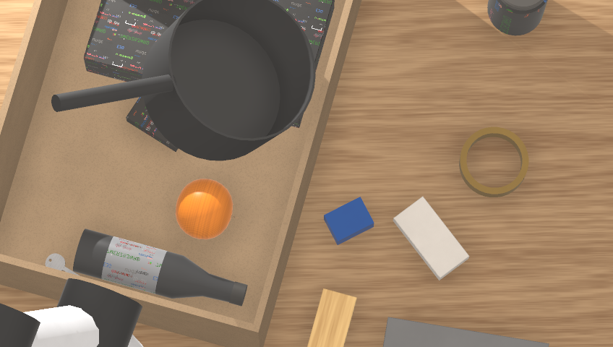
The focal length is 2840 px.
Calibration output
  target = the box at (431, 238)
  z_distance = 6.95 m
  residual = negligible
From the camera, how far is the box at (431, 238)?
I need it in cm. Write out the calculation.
Distance from the camera = 695.0 cm (from the question)
So the depth is 695.0 cm.
